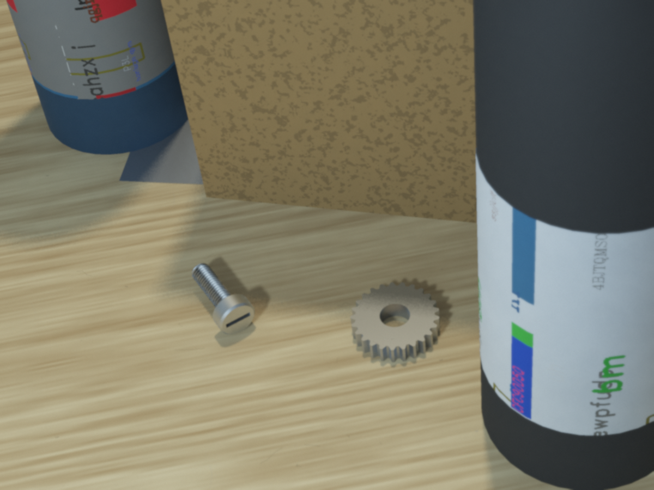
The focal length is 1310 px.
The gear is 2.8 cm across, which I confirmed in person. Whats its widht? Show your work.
True size ≈ 2.8 cm (your figure)
There's nothing to calculate: the width is 2.8 cm.
